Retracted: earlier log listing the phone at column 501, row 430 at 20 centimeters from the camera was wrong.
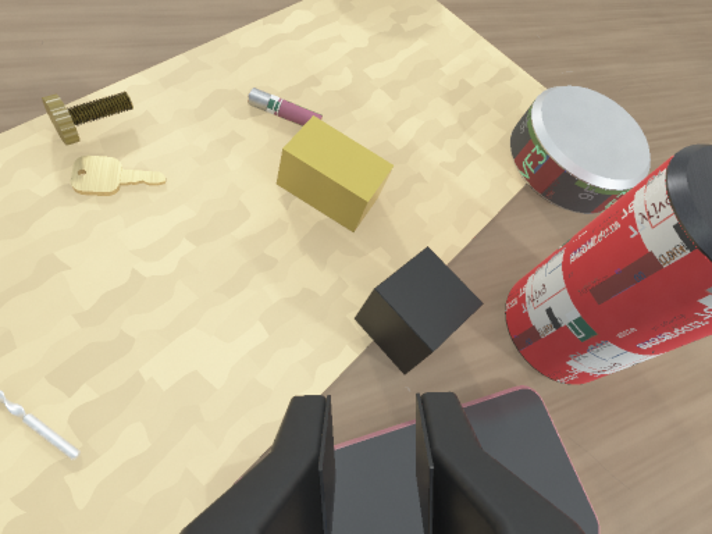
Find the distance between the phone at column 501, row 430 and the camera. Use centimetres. 23.4 centimeters
